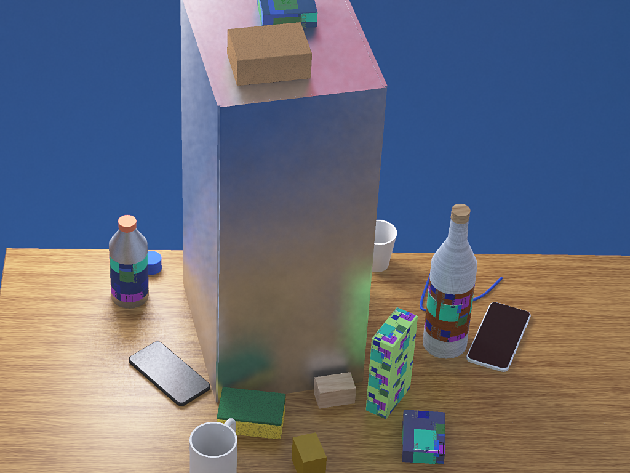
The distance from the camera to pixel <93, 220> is 4.35 m.
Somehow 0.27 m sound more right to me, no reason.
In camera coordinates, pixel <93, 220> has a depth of 4.35 m.
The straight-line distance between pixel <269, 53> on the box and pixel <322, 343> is 0.56 m.
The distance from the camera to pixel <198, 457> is 2.85 m.
